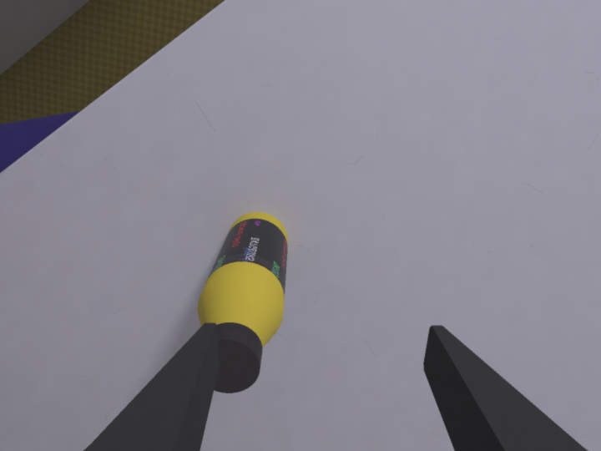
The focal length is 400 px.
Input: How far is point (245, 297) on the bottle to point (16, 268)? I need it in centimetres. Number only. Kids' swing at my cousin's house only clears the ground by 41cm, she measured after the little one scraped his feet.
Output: 23.9
